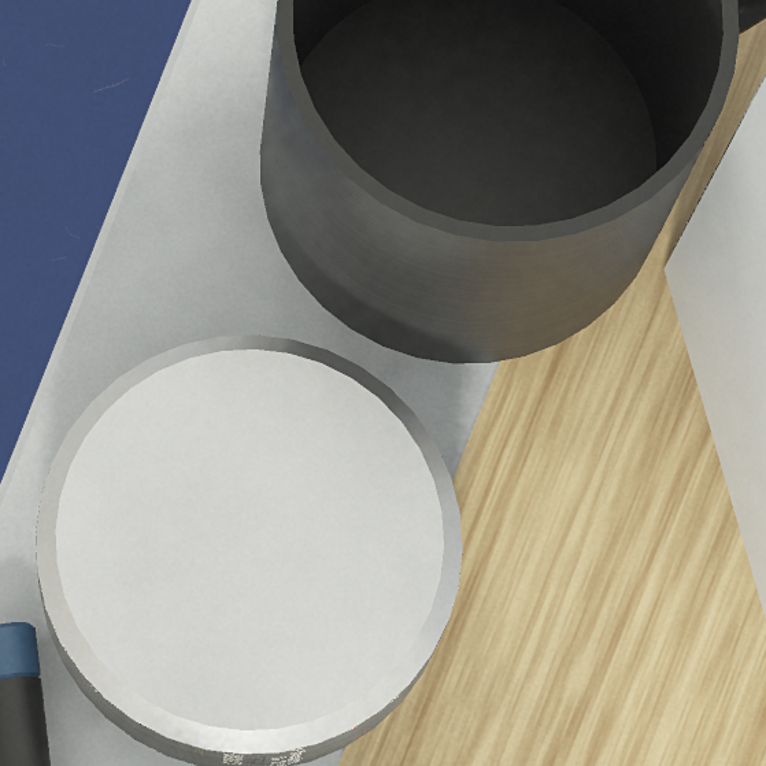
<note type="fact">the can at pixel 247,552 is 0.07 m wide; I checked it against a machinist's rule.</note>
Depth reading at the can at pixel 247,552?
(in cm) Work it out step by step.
Actual size ≈ 7.0 cm (as stated)
Edge pixels: (55, 456), (435, 646)
Size in the image = √((435 − 55)² + (646 − 456)²) = 425 px
Focal length ≈ 3740 px
Depth = focal length × actual size / size in the image = 3740 × 7.0 / 425 = 61.6 cm
